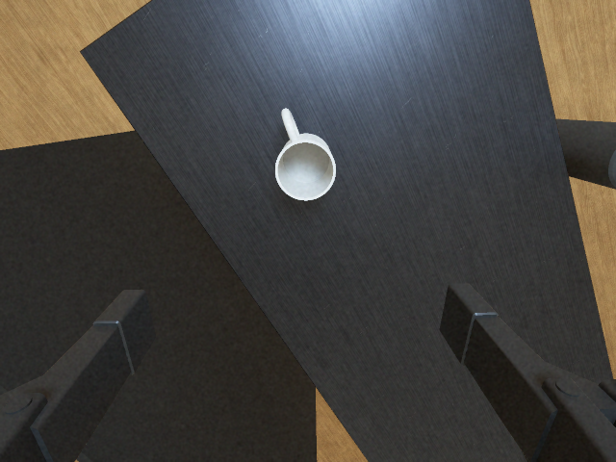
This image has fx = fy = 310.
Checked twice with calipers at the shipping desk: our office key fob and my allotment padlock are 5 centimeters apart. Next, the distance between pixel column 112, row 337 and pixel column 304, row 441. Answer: about 127.2 centimeters
